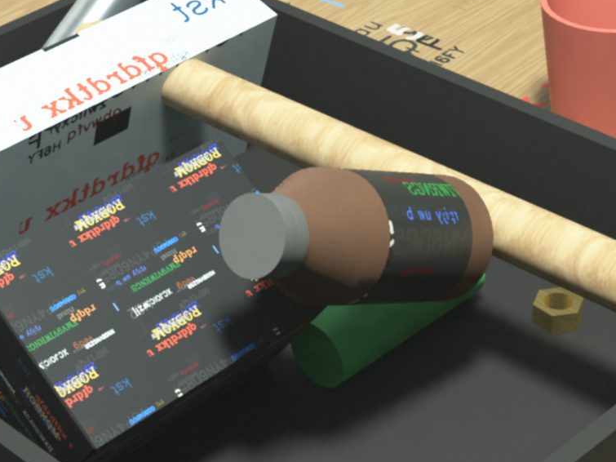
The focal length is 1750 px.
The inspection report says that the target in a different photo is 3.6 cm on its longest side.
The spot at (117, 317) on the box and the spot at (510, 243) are 15.5 cm apart.
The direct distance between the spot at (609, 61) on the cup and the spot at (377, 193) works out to 24.1 cm.
